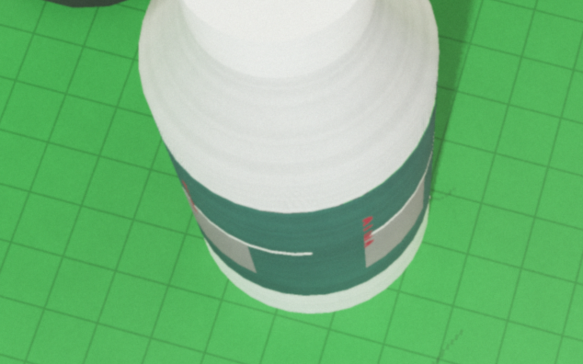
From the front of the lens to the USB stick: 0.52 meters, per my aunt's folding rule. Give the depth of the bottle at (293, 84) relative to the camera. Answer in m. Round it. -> 0.23
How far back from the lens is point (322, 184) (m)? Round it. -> 0.25
